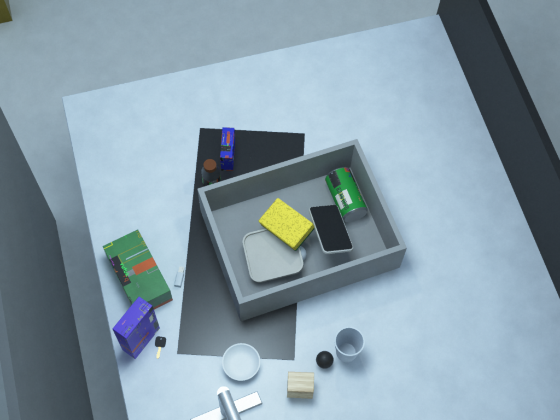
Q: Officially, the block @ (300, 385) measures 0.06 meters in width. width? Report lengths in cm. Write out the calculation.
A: Real size ~ 6.0 cm (given)
There's nothing to calculate: the width is 6.0 cm.
